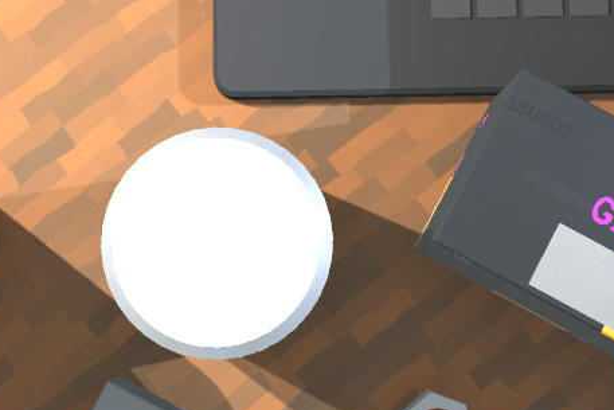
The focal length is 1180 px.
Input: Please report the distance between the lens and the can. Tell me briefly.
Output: Approximately 14.6 in.
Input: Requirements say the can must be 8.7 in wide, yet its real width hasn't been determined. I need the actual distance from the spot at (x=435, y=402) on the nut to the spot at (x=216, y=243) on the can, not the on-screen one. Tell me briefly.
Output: Roughly 5.4 in.
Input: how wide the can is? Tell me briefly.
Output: Close to 2.9 in.
